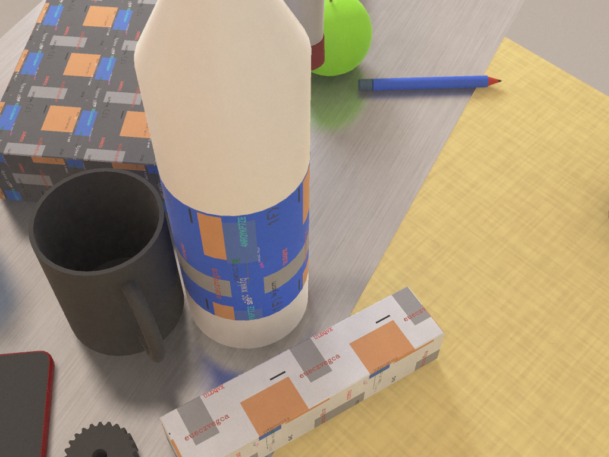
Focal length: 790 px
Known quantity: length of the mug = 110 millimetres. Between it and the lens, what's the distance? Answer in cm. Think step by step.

Real size ~ 11.0 cm (your figure)
Edge pixels: (84, 170), (126, 355)
Size in pixels = sqrt((126 - 84)**2 + (355 - 170)**2) = 190 px
Distance from the camera = focal length * real size / size in pixels = 790 * 11.0 / 190 = 45.7 cm
